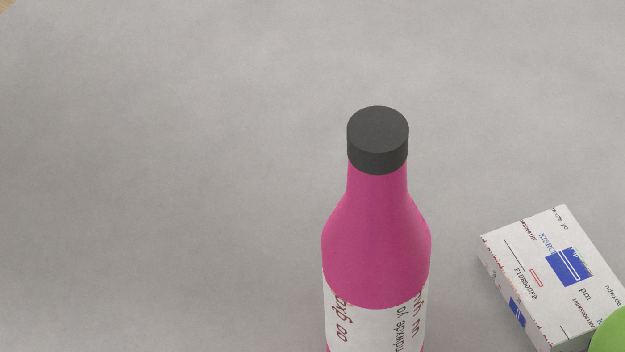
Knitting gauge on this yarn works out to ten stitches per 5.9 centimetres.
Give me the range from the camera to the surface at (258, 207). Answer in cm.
81.9
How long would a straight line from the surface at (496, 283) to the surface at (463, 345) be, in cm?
5.1
